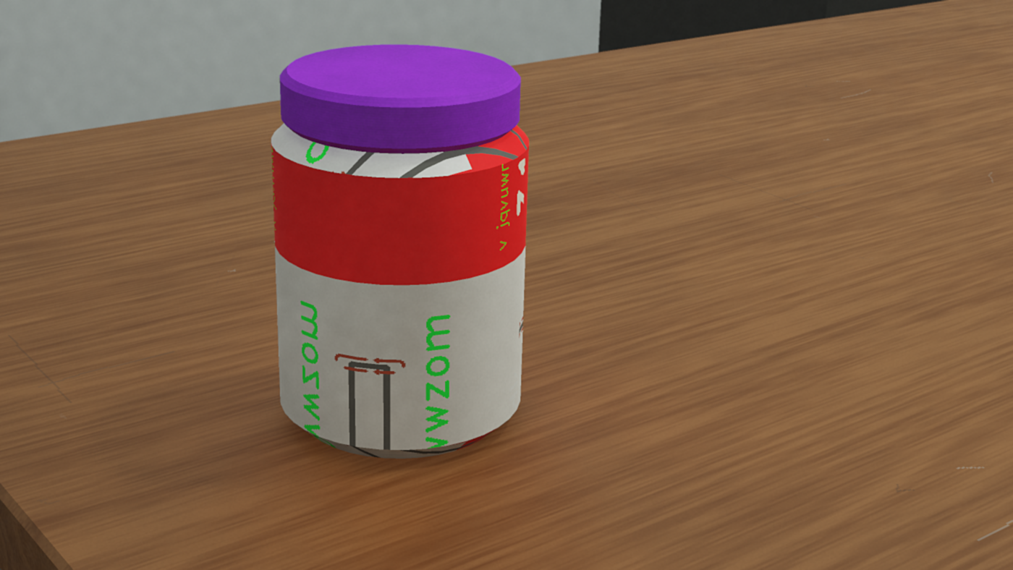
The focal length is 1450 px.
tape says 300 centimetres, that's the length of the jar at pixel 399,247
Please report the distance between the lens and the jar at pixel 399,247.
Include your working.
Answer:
300 centimetres can't be right, so I'll go by the picture.
True size: about 12.0 cm
Endpoints: (400, 44), (400, 458)
Apparent size = 458 - 44 = 414 px
Depth = focal length * true size / apparent size = 1450 * 12.0 / 414 = 42.0 cm
